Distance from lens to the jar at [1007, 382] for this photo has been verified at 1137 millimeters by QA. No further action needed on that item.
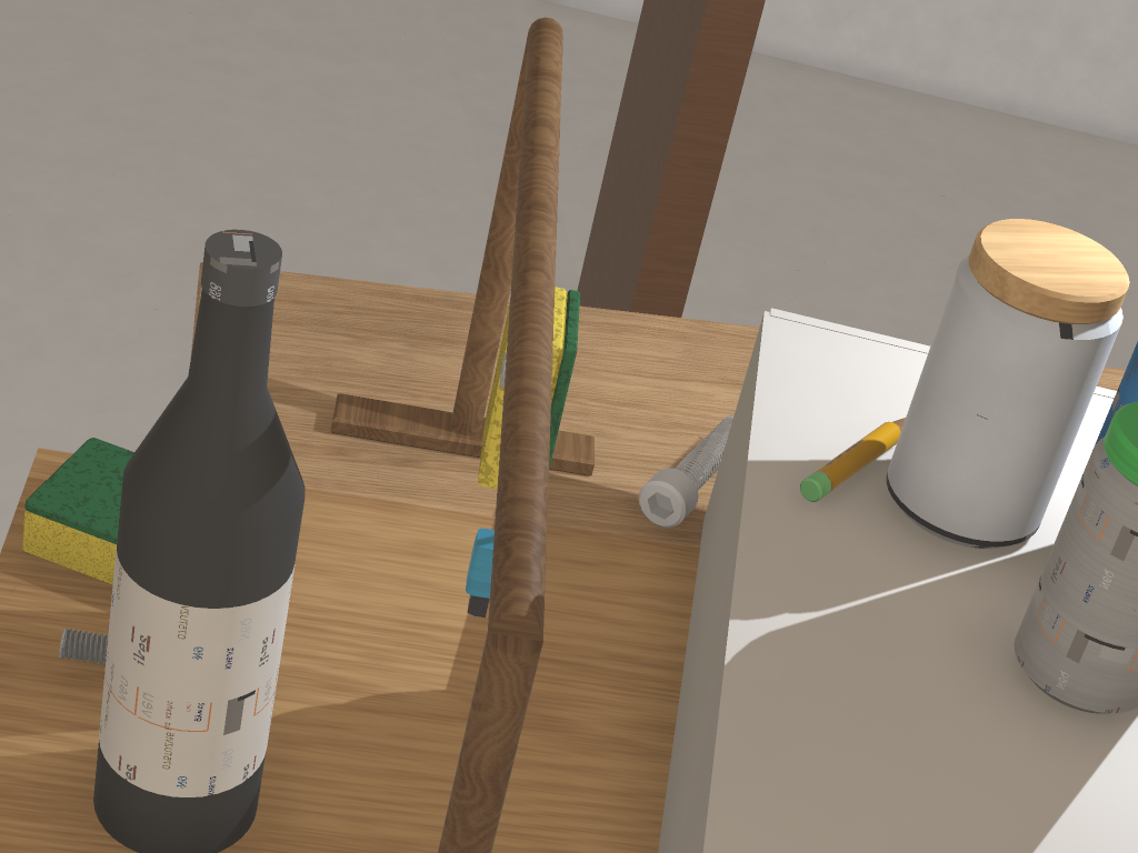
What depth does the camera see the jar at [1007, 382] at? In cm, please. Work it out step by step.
Depth = 113.7 cm (given)
There's nothing to calculate: the depth is 113.7 cm.
